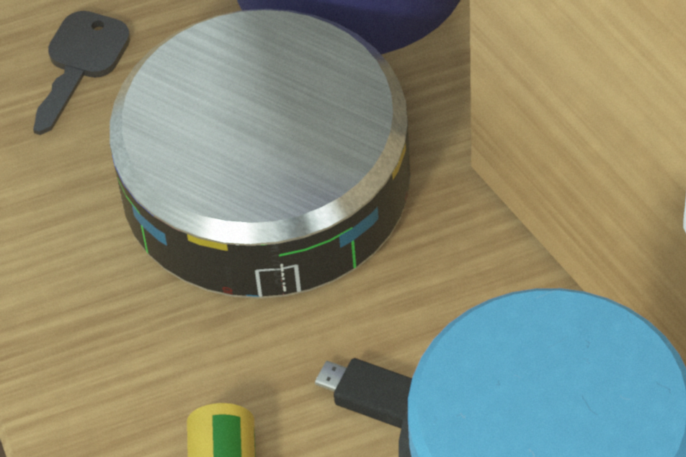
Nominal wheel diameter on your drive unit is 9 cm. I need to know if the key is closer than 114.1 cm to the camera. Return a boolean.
true
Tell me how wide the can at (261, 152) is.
The can at (261, 152): about 8.3 cm.
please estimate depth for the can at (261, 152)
66.3 cm, roughly.
